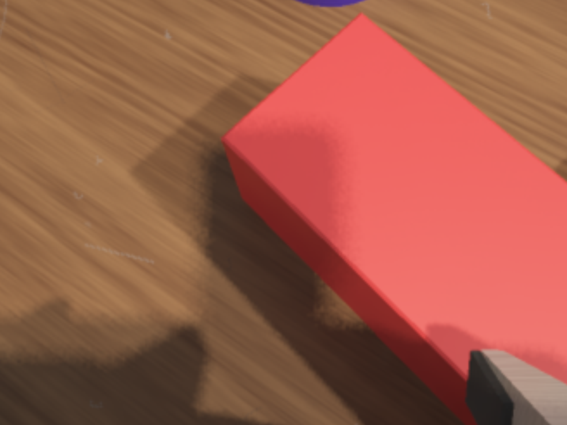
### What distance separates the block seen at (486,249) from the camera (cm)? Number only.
17.2

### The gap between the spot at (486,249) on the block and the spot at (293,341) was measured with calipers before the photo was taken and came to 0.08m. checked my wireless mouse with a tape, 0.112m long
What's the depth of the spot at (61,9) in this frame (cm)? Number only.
26.6

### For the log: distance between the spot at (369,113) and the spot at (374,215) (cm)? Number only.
2.8

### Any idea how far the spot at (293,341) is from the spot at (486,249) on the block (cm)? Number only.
8

